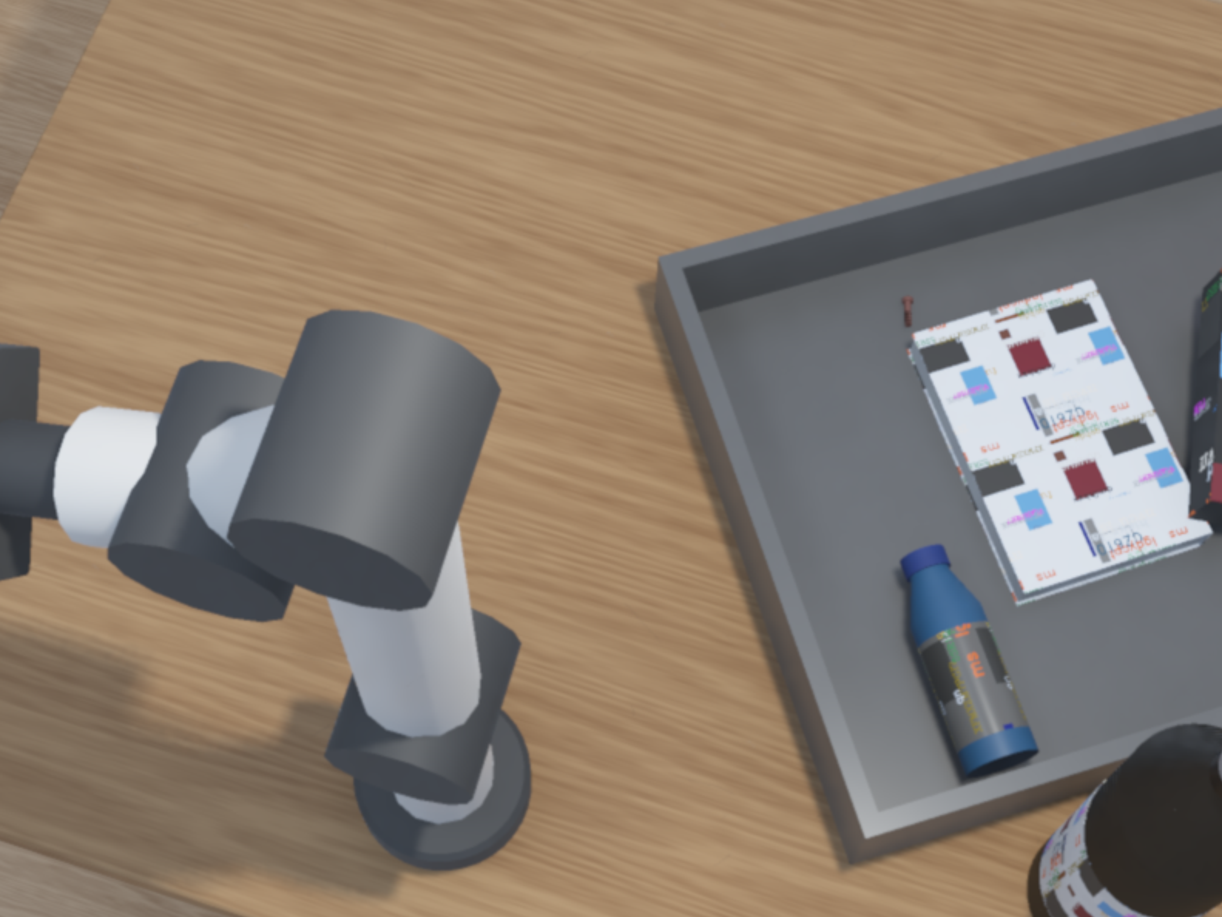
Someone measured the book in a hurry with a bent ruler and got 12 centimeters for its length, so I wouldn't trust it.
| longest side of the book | 19.6 centimeters. |
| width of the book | 13.6 centimeters. |
